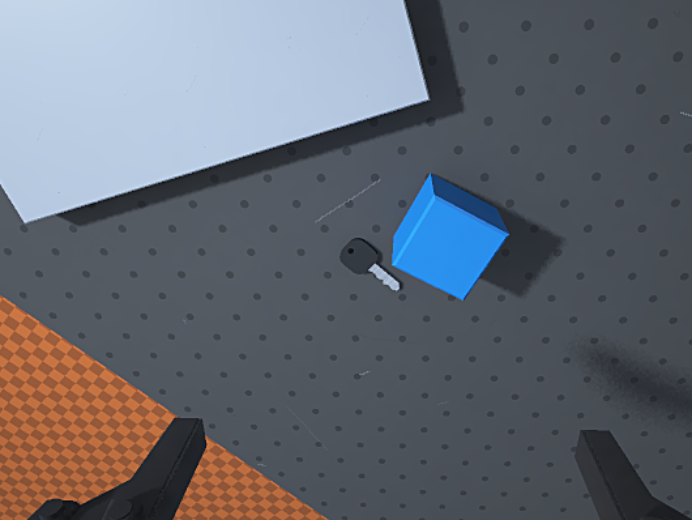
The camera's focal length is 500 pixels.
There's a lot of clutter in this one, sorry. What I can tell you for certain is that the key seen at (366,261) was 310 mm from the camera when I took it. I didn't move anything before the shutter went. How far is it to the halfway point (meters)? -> 0.155 m
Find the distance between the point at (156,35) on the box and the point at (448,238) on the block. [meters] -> 0.175 m
